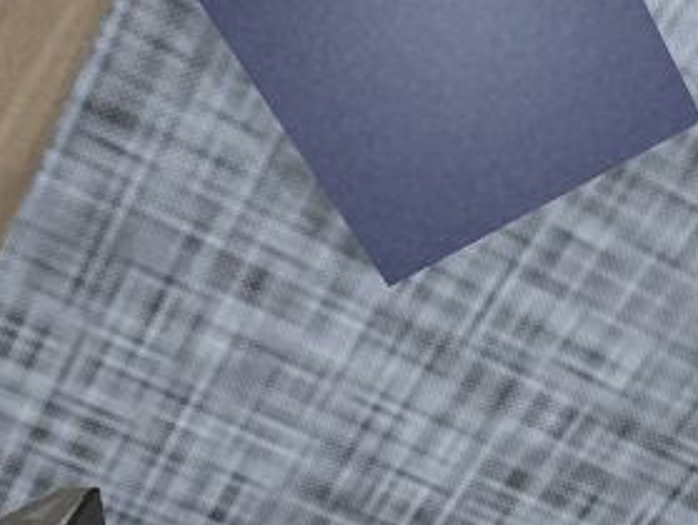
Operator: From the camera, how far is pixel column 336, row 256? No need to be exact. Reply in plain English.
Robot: The camera is 19 centimeters from pixel column 336, row 256.
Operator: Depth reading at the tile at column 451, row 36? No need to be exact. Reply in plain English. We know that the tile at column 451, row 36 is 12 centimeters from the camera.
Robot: From what you told me, 12 centimeters.
